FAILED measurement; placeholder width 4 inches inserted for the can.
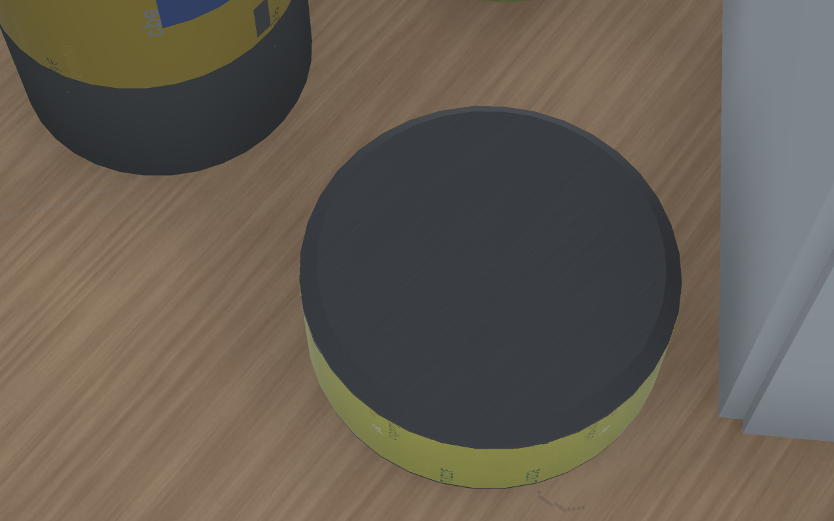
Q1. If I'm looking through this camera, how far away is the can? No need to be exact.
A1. 13 inches

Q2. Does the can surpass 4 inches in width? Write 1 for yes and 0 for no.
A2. 0

